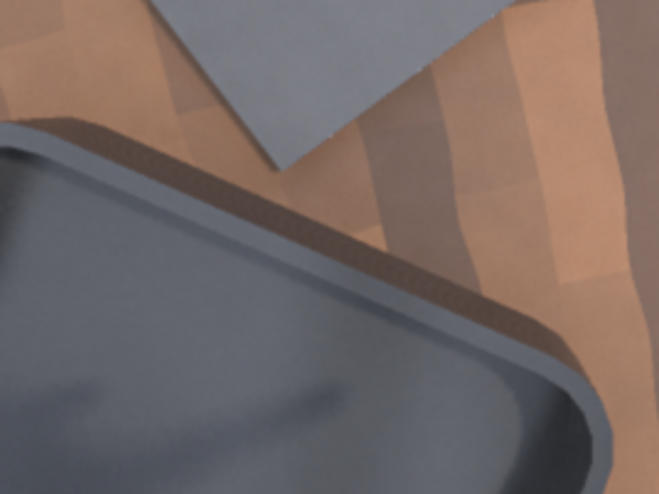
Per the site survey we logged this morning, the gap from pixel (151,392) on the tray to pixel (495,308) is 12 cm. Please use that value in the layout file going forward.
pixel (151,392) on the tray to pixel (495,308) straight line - 12 cm.
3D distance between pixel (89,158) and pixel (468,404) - 14.3 cm.
